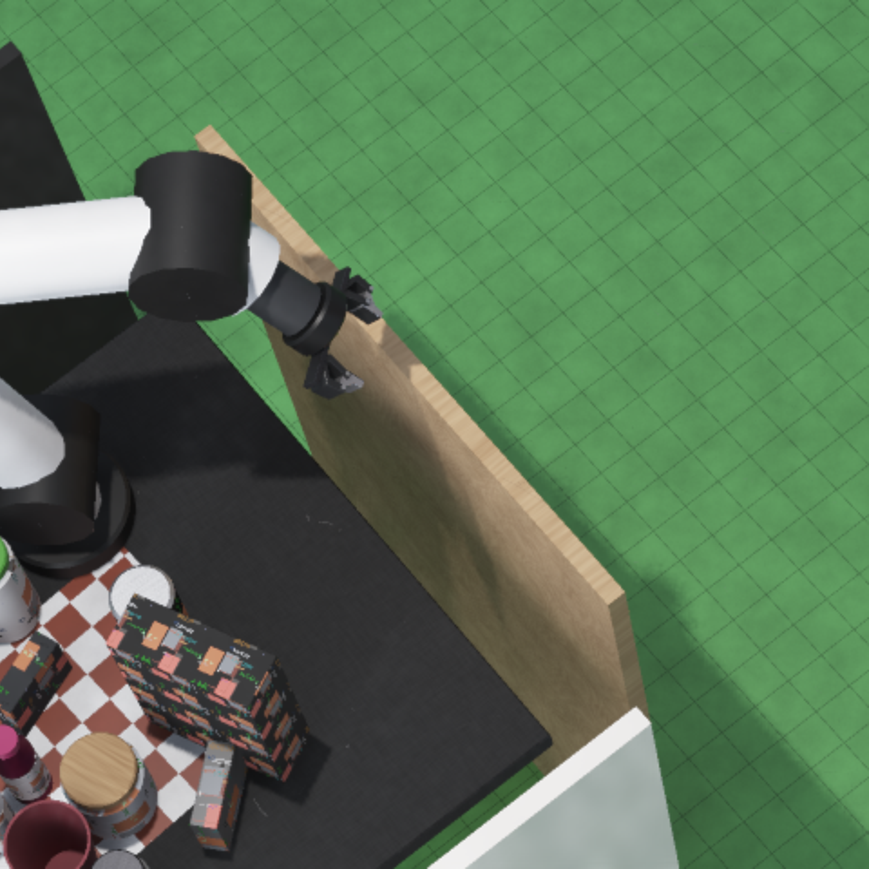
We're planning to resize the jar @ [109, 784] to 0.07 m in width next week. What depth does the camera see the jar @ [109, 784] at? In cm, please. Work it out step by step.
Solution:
Real size ≈ 7.6 cm
Edges: (76, 806), (142, 762)
Apparent size = √((142 − 76)² + (806 − 762)²) = 79 px
Focal length ≈ 3650 px
Depth = focal length × real size ÷ apparent size = 3650 × 7.6 ÷ 79 = 351.1 cm
